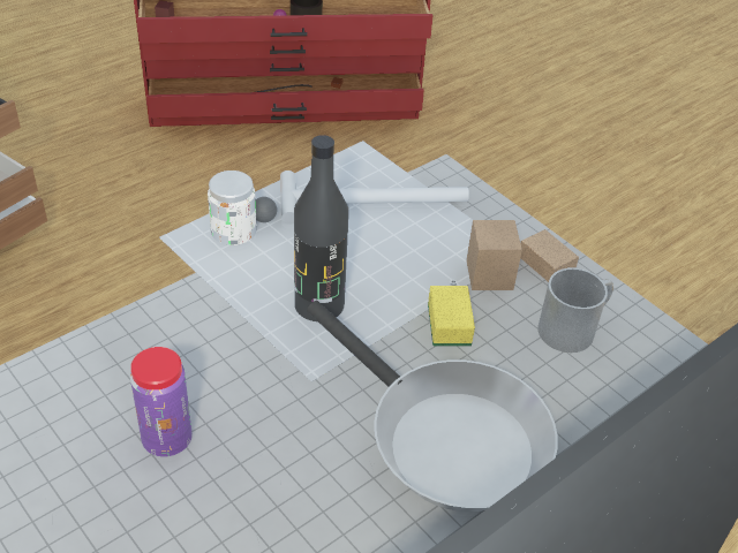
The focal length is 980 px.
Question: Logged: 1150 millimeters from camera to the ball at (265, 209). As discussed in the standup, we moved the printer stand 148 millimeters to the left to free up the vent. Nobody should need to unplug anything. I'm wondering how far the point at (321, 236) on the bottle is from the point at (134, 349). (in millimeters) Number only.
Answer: 231

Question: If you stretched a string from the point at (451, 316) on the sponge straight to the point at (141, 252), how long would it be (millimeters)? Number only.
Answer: 1079

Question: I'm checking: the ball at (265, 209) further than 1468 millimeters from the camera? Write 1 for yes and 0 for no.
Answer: 0

